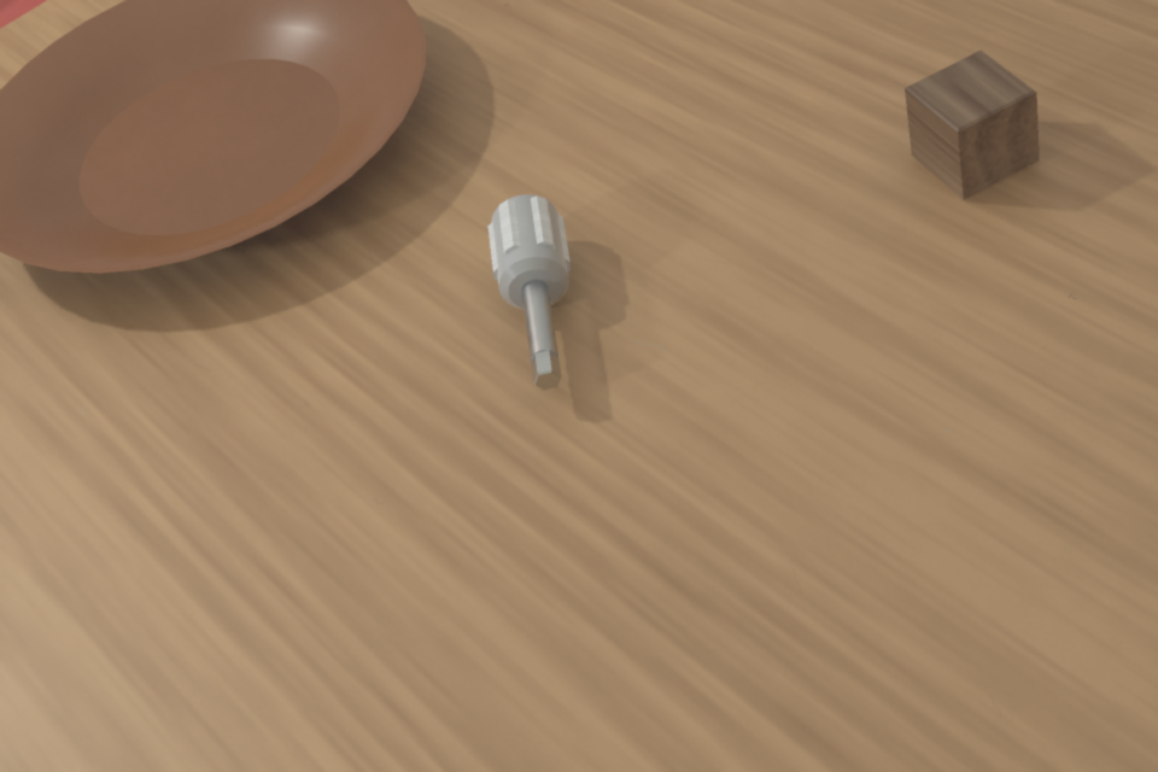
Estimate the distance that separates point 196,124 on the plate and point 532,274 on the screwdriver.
8.3 inches.

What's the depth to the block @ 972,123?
23.1 inches.

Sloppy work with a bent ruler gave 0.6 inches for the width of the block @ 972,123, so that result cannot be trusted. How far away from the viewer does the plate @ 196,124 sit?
28.9 inches.

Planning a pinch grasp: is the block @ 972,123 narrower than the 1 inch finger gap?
No.

